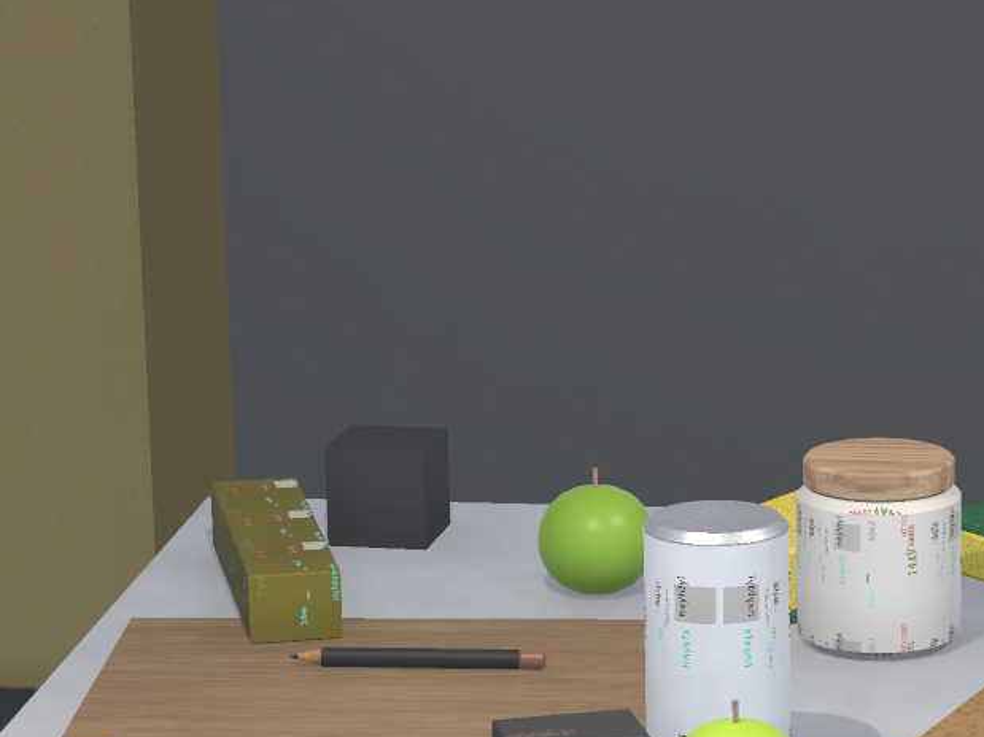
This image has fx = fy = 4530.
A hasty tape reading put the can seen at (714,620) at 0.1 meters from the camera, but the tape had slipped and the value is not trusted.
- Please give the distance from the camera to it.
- 2.03 meters, roughly.
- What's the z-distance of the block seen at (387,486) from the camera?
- Its depth is about 2.44 meters.
